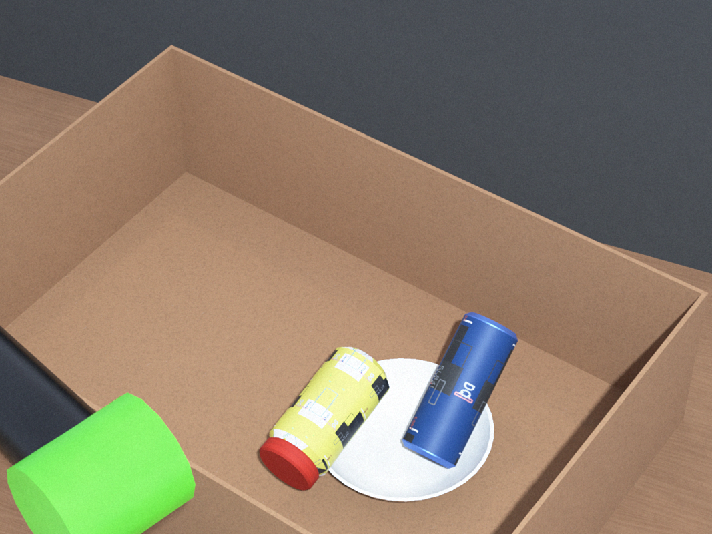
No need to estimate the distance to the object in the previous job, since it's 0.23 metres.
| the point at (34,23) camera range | 2.24 metres. |
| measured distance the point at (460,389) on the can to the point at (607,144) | 0.6 metres. |
